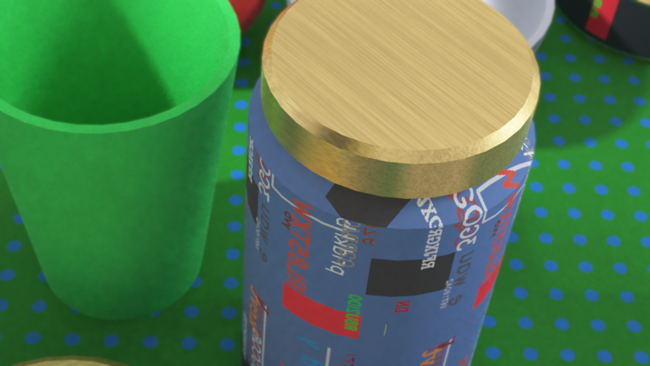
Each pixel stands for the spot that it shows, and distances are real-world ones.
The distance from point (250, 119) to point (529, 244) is 0.16 m.
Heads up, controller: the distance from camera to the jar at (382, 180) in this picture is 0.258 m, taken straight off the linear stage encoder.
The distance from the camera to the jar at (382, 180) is 0.258 m.
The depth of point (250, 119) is 0.286 m.
